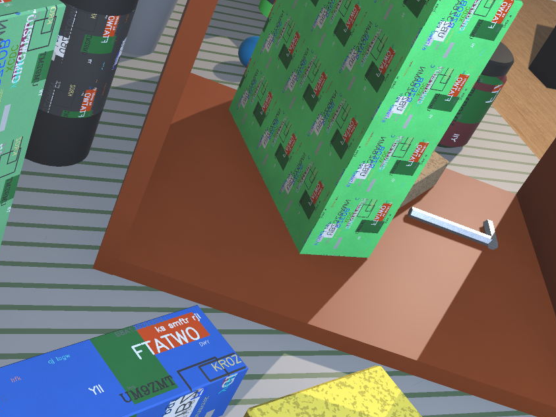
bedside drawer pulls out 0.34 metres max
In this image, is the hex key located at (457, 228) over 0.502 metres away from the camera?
yes
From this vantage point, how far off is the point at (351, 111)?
The camera sees the point at (351, 111) at a depth of 0.524 metres.
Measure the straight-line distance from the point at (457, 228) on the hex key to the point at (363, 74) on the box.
Measured in 3D, the distance from the point at (457, 228) on the hex key to the point at (363, 74) on the box is 0.191 metres.
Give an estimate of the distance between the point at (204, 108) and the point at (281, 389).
The Euclidean distance from the point at (204, 108) to the point at (281, 389) measures 0.261 metres.
